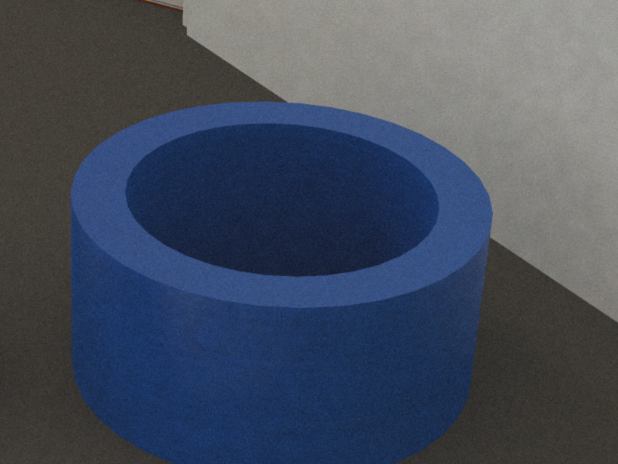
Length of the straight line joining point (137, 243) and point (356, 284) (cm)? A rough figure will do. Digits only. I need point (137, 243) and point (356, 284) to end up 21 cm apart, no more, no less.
5
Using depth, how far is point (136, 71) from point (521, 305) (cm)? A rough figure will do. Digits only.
18
